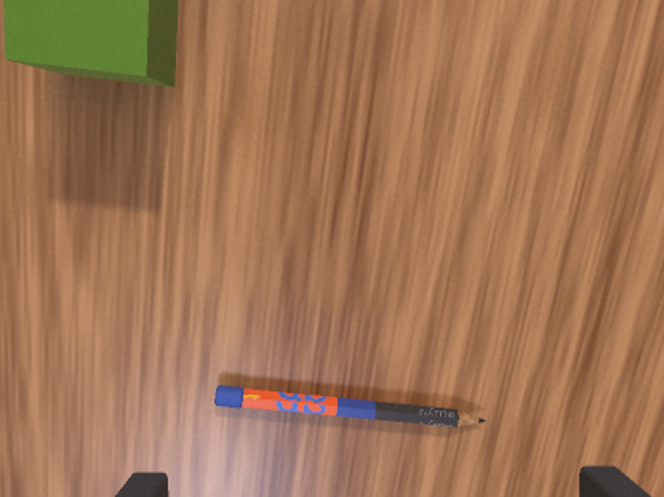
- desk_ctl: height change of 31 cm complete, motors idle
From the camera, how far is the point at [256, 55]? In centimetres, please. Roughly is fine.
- 21 cm
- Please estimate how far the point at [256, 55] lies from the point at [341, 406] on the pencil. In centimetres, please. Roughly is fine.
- 15 cm
